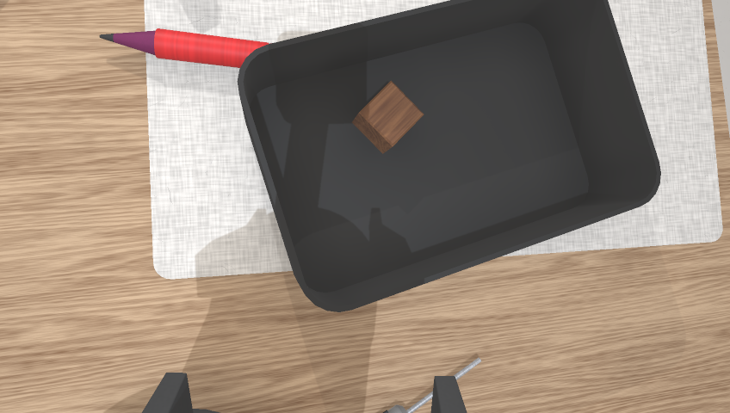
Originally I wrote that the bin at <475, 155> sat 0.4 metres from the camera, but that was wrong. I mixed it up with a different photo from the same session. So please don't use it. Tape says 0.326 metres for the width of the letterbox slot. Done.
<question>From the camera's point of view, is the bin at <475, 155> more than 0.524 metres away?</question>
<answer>No.</answer>
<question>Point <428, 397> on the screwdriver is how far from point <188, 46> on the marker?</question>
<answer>0.272 metres.</answer>
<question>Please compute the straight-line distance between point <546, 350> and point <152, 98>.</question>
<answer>0.32 metres.</answer>
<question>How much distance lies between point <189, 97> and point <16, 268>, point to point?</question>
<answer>0.146 metres.</answer>
